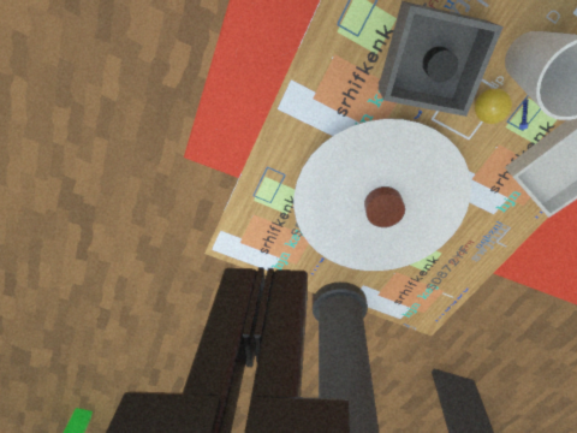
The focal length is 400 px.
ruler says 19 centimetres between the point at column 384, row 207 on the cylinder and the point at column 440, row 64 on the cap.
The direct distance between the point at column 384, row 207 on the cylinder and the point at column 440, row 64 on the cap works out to 19 centimetres.
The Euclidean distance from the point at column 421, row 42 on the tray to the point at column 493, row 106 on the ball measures 11 centimetres.
